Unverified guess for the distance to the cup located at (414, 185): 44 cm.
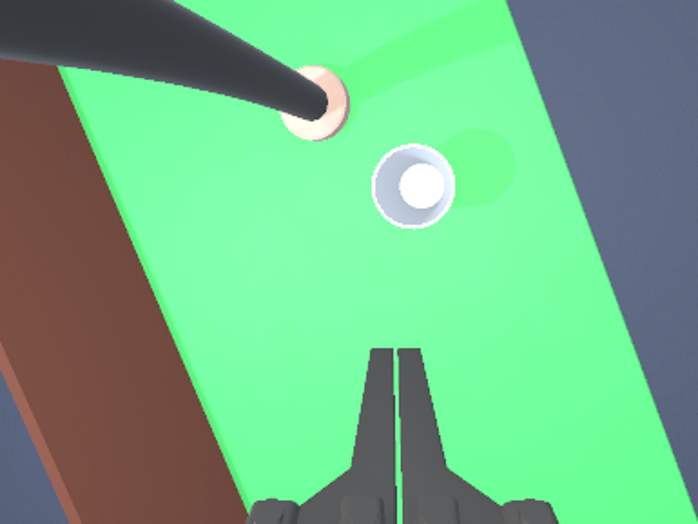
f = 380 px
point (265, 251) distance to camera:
54 cm.
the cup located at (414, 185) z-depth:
46 cm.
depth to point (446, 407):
51 cm.
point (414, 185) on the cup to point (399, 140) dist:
6 cm.
